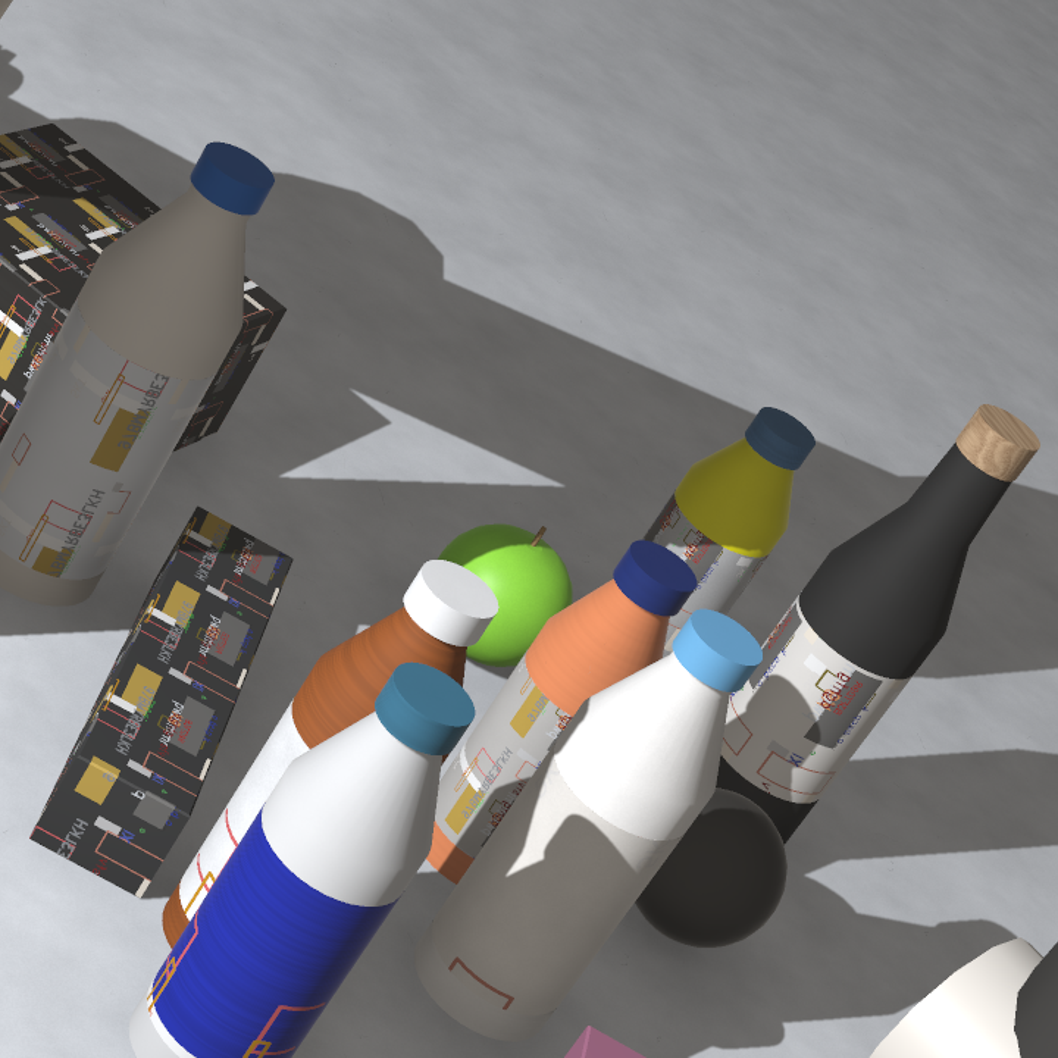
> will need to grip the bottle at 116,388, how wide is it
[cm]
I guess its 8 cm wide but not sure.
For the bottle at 116,388, the width is 6.2 cm.
